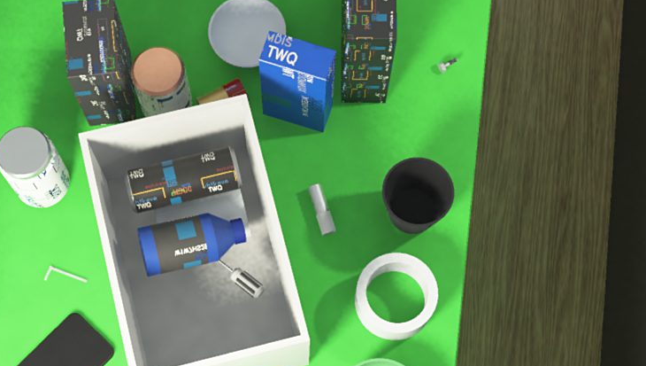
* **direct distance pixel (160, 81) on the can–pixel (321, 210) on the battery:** 0.26 m
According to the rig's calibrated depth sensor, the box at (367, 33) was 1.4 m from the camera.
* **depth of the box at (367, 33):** 1.4 m
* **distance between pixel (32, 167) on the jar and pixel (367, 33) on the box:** 0.39 m
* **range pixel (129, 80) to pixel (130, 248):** 0.2 m
